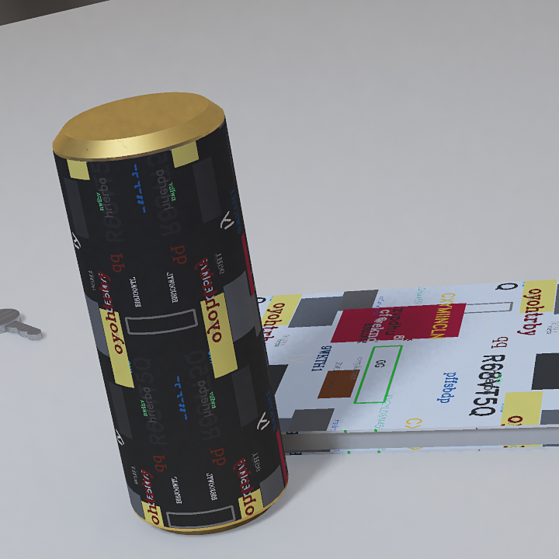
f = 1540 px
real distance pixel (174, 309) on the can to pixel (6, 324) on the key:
23.2cm
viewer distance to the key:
67.8cm
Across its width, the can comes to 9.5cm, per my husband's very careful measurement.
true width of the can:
9.5cm
